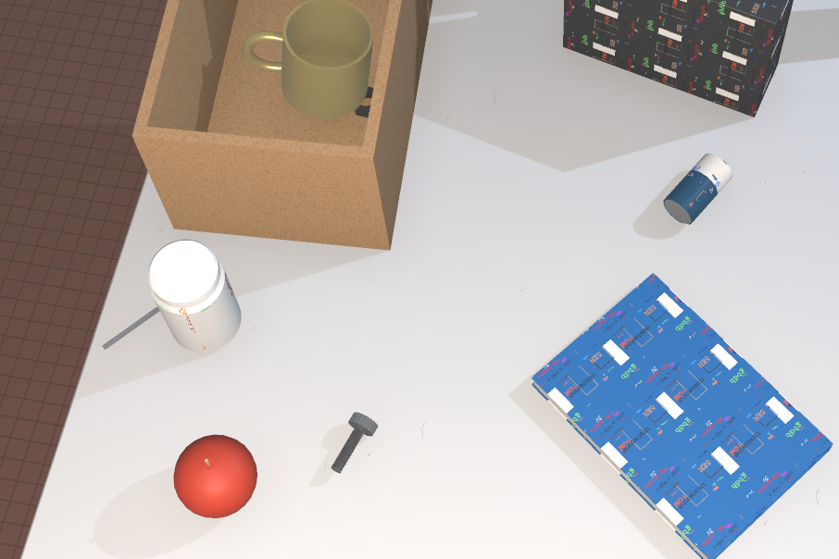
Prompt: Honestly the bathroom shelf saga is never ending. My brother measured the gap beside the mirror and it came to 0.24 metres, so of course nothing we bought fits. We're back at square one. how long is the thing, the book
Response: 0.21 metres

